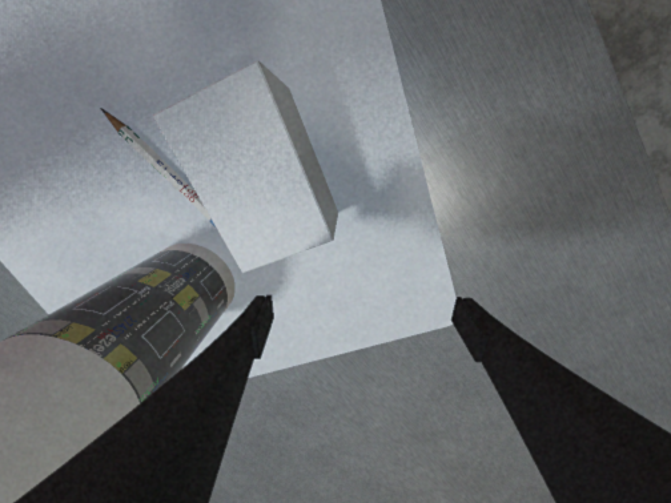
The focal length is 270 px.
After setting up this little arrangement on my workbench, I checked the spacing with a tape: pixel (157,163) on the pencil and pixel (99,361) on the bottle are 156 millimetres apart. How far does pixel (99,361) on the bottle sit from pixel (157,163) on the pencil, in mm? 156 millimetres.
